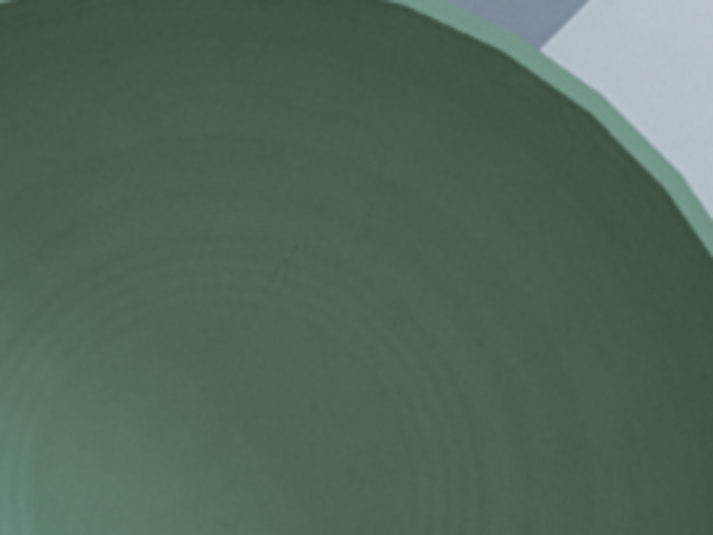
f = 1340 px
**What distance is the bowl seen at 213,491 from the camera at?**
Around 257 millimetres.

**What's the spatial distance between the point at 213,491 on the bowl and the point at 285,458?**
That's roughly 15 millimetres.

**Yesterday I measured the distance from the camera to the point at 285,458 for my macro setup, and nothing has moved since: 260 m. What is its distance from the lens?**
Roughly 257 millimetres. The 260 m figure must have the wrong number or unit.

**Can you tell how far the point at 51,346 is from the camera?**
That's 253 millimetres.

